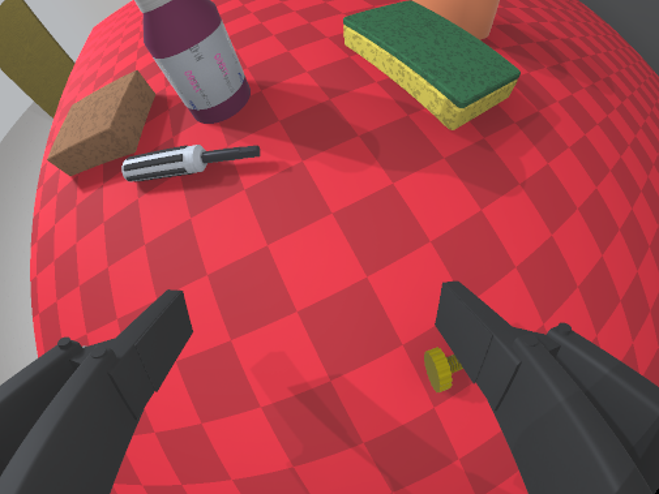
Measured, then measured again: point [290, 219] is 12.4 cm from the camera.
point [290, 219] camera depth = 12.4 cm
